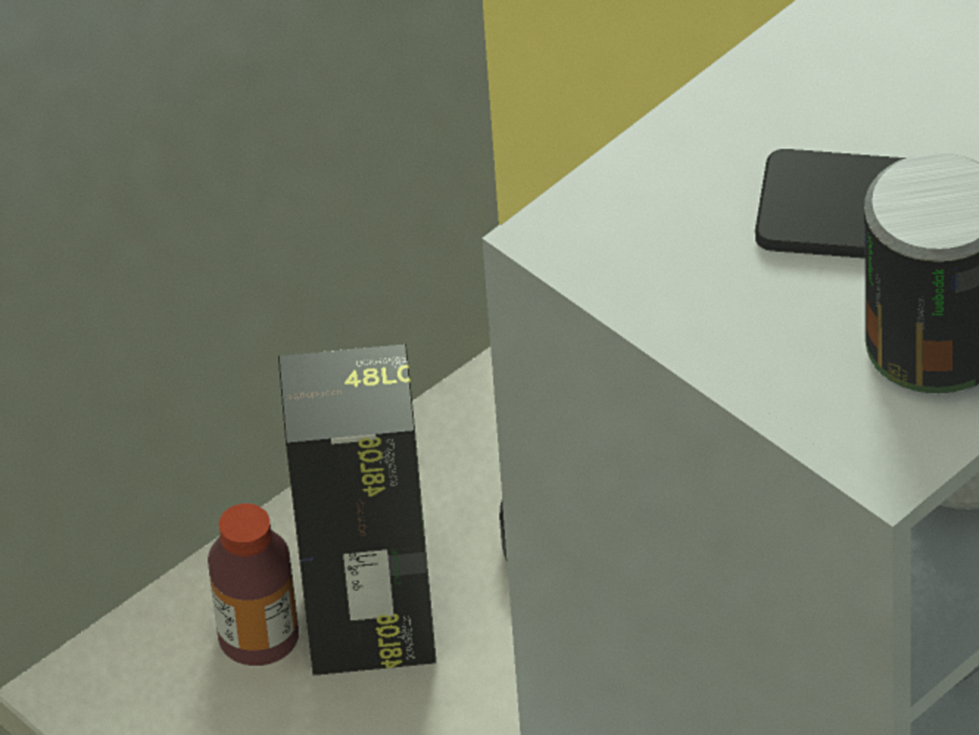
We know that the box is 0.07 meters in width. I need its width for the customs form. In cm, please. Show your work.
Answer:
Actual span ≈ 7.0 cm, as given
So the width is 7.0 cm.
